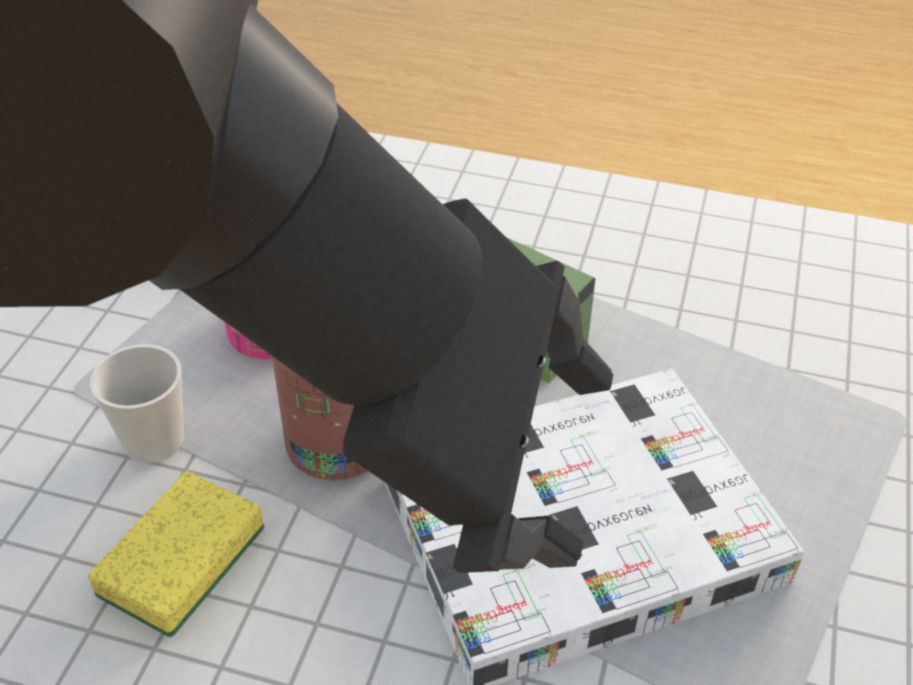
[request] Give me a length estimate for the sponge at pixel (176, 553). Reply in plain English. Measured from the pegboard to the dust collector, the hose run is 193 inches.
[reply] About 5 inches.
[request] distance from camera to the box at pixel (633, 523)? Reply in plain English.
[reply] About 33 inches from the camera.
